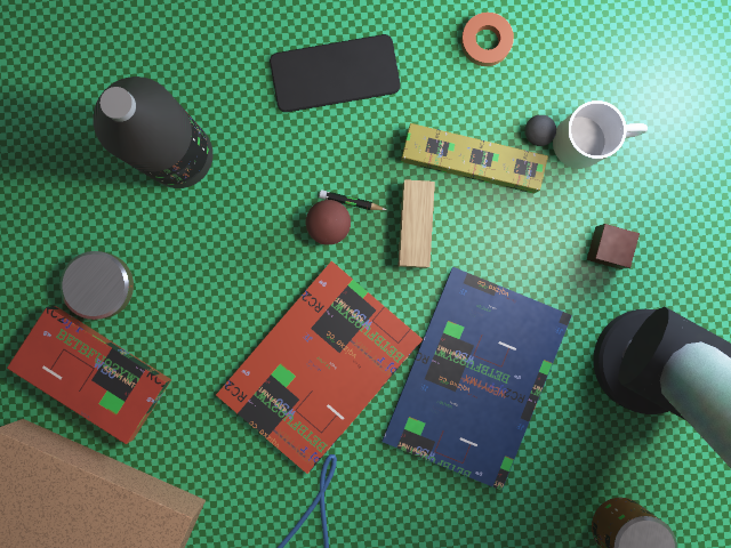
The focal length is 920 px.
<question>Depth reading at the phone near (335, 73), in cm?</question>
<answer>117.5 centimetres</answer>
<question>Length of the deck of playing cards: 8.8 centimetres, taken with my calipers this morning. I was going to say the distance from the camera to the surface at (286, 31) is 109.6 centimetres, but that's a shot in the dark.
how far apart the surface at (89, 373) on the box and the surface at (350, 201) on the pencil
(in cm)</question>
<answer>38.8 centimetres</answer>
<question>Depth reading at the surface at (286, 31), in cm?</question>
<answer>118.4 centimetres</answer>
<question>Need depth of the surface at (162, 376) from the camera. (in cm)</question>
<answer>115.6 centimetres</answer>
